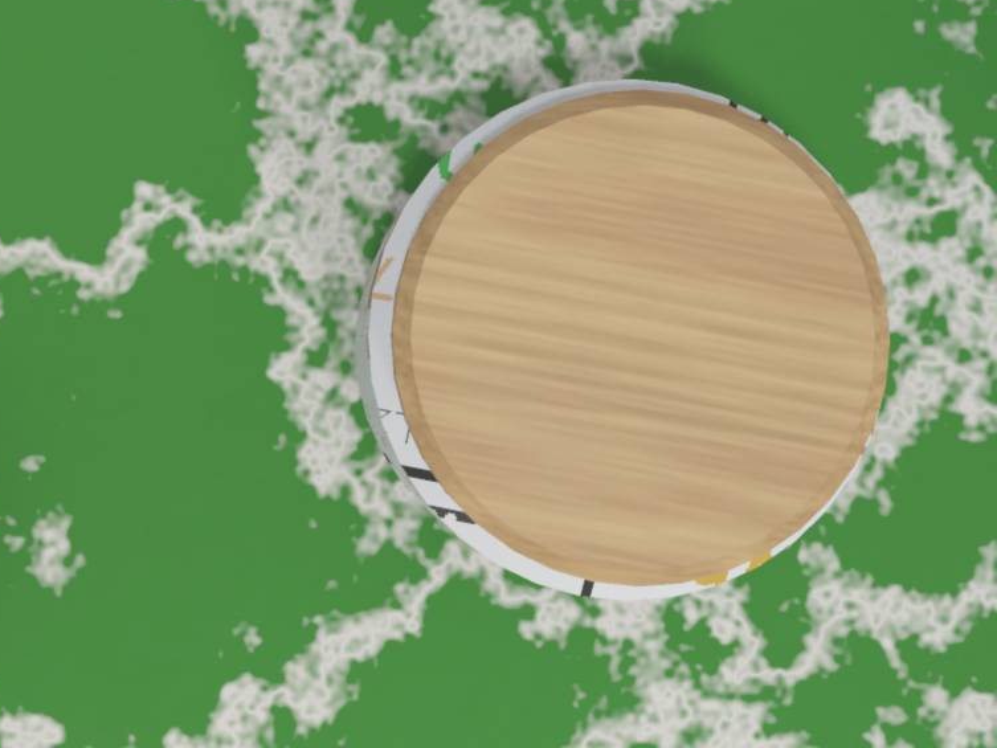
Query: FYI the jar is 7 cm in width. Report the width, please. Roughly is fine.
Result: 7 cm
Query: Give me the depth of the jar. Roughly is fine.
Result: 55 cm
